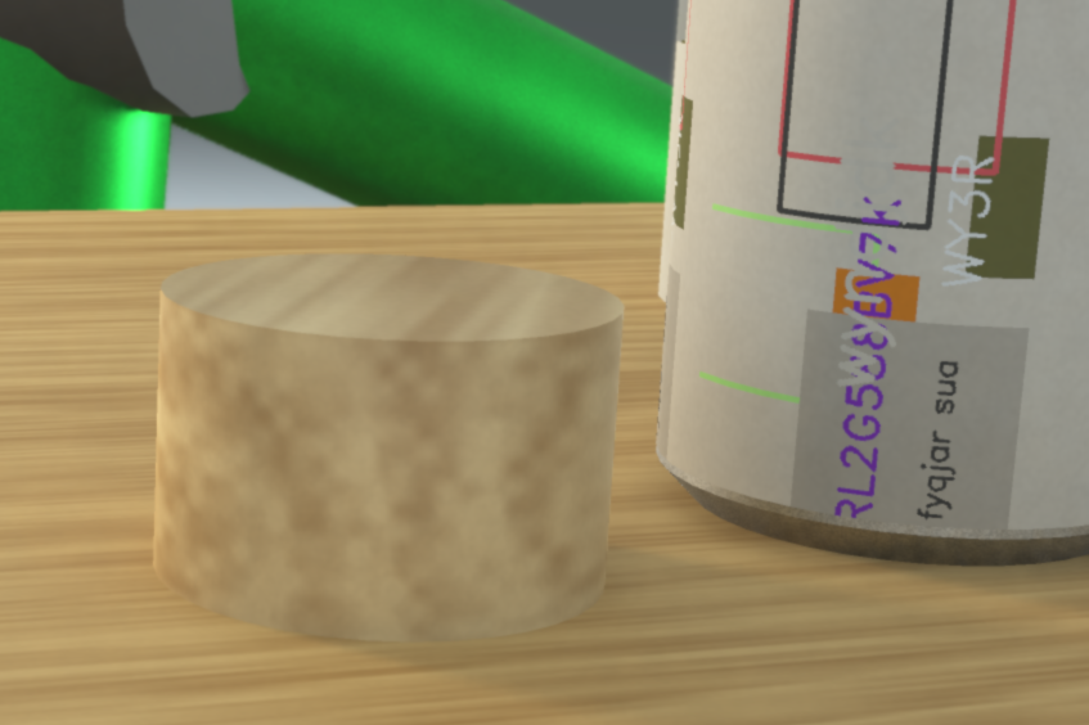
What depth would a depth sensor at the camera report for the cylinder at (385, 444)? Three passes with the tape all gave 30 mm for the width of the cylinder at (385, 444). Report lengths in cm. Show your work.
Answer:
Real size ≈ 3.0 cm (from the question)
Edge pixels: (157, 439), (612, 456)
Size in the image = √((612 - 157)² + (456 - 439)²) = 455 px
Focal length ≈ 2400 px
Distance from the camera = focal length · real size / size in the image = 2400 · 3.0 / 455 = 15.8 cm
